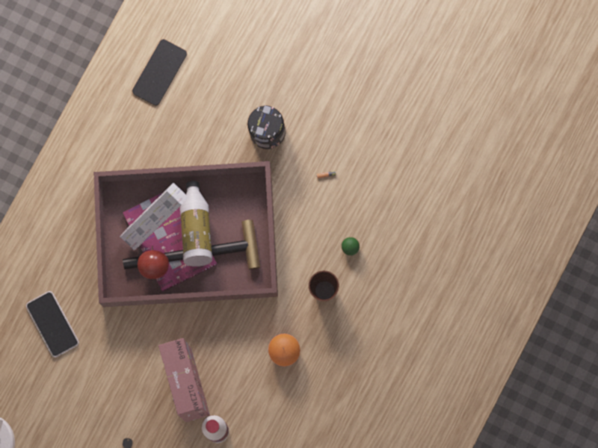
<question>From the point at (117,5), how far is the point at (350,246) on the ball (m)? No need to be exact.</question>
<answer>1.4 m</answer>
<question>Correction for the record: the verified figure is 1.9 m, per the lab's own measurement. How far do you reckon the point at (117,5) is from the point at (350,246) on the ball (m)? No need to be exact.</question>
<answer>1.9 m</answer>
